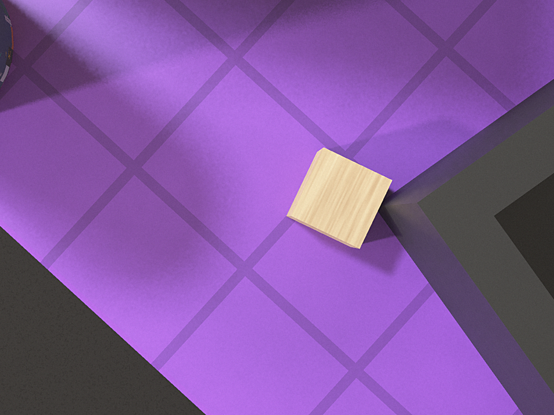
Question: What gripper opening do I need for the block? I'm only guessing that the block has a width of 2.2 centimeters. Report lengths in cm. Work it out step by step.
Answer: Depth ≈ 32.6 cm
Endpoints: (303, 180), (375, 215)
Span in pixels = √((375 − 303)² + (215 − 180)²) = 80 px
Focal length ≈ 1100 px
Physical span = depth × span in pixels ÷ focal length = 32.6 × 80 ÷ 1100 = 2.4 cm
